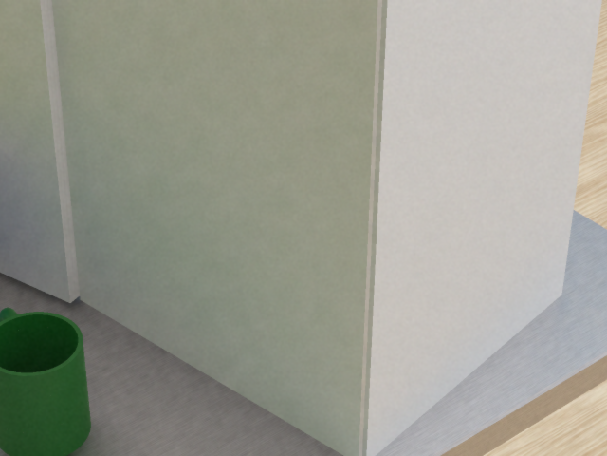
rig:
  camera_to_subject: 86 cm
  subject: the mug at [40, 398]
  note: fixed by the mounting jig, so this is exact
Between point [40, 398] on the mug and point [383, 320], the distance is 19.8 cm.
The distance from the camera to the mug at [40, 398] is 86 cm.
